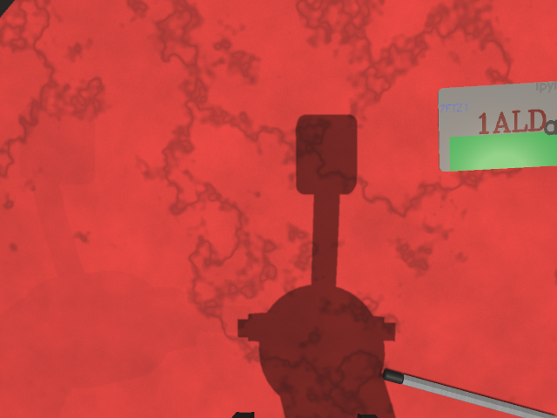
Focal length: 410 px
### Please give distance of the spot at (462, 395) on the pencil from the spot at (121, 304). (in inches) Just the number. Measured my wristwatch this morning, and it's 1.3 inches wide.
9.7

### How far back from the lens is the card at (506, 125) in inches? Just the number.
10.2

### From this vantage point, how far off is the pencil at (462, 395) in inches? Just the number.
10.9

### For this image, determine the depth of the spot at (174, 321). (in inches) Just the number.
11.7

